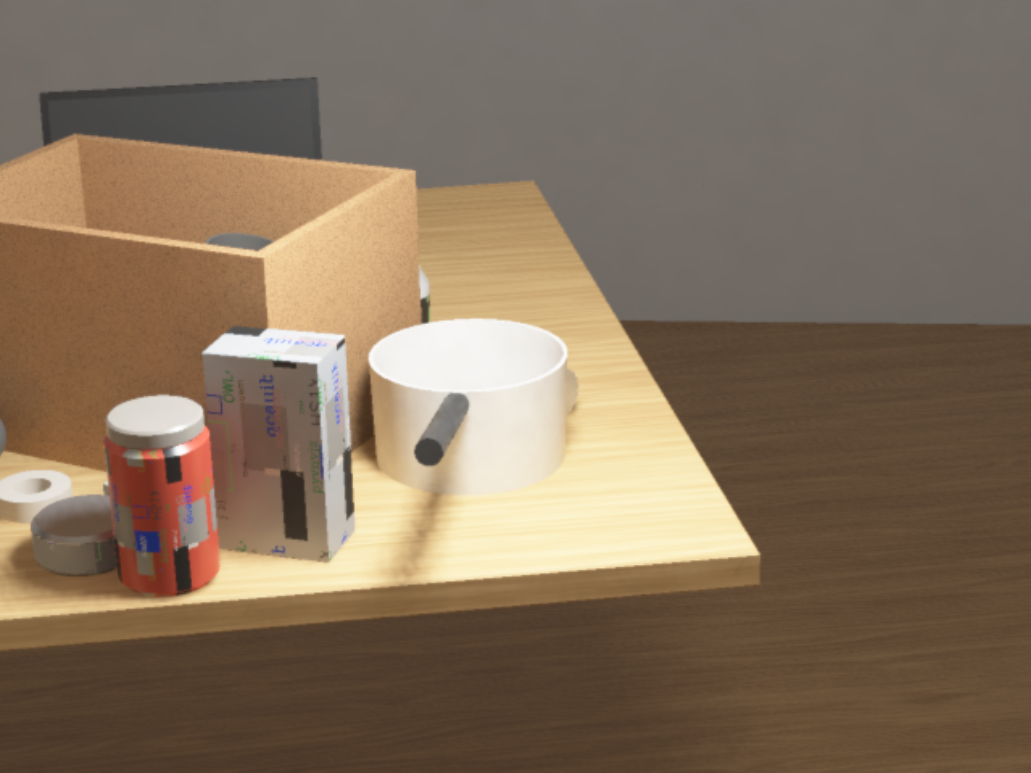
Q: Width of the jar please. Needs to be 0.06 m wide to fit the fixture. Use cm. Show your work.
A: Distance ≈ 152.8 cm
Edge pixels: (109, 501), (213, 491)
Apparent span = √((213 − 109)² + (501 − 491)²) = 104 px
Focal length ≈ 2010 px
True span = distance × apparent span / focal length = 152.8 × 104 / 2010 = 7.9 cm
